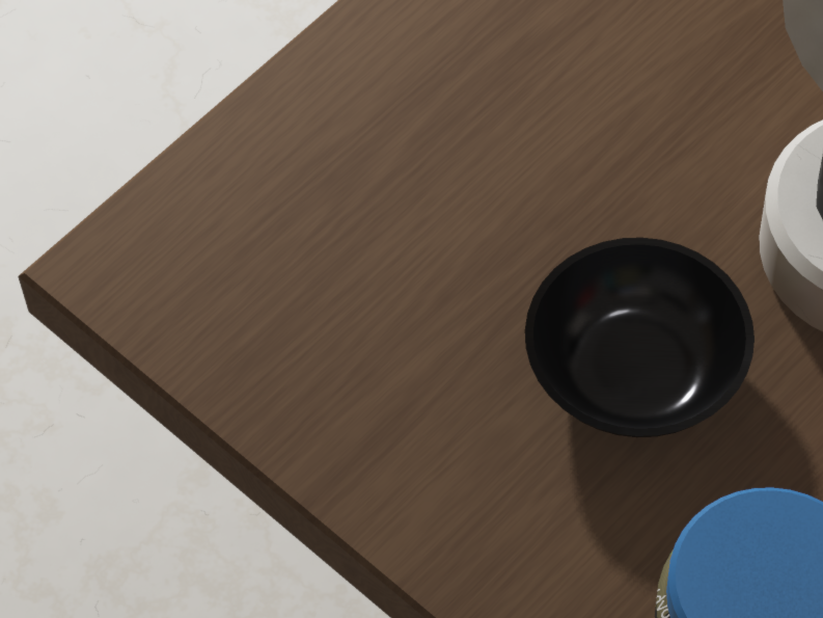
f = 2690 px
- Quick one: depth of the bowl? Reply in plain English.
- It's roughly 97.4 cm from the lens.
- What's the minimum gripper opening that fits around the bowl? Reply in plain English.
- Approximately 8.1 cm.
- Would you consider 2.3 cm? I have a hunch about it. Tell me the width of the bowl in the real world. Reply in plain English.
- About 8.1 cm across.
